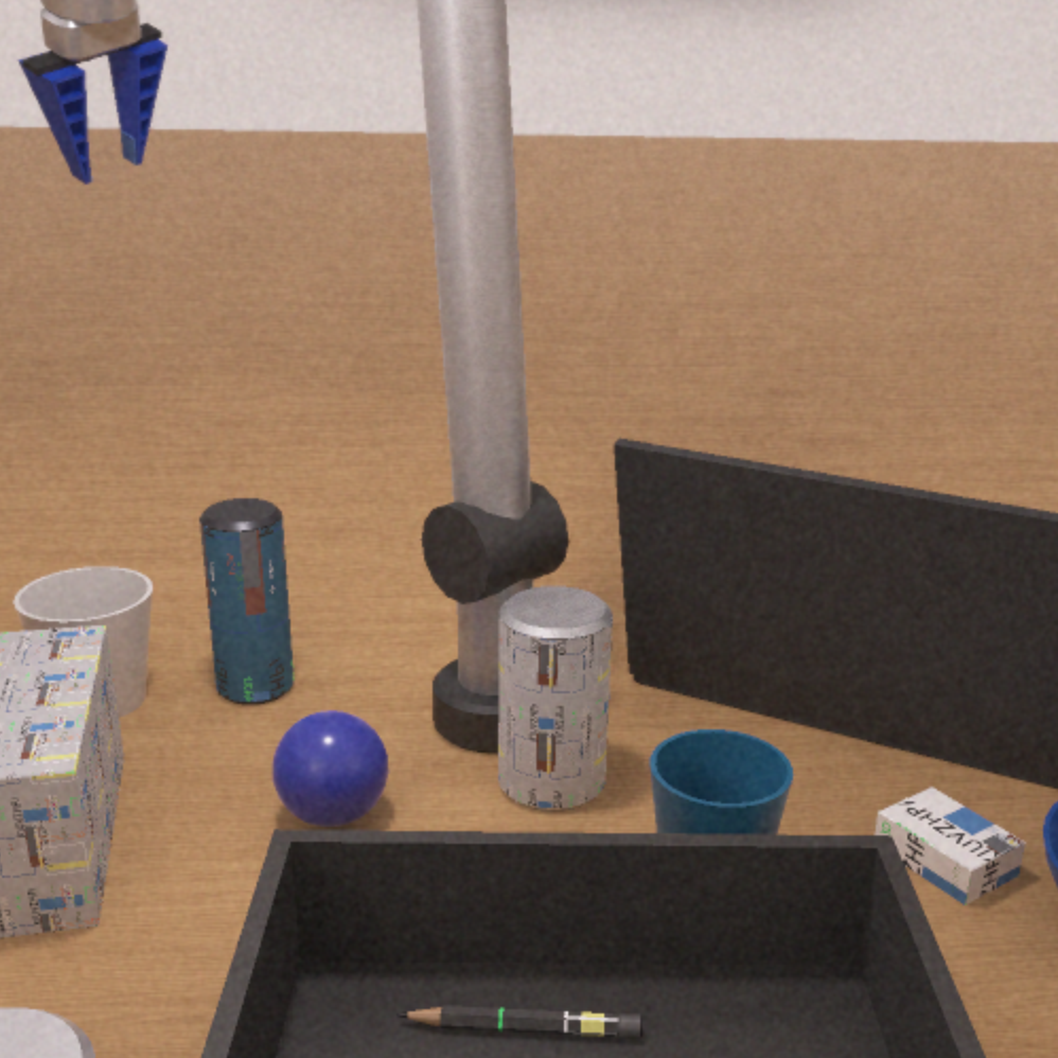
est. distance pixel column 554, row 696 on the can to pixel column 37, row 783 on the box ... 27.5 cm
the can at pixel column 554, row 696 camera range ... 72.8 cm
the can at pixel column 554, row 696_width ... 6.3 cm
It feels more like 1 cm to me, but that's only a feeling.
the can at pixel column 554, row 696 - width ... 6.3 cm
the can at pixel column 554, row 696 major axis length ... 13.3 cm
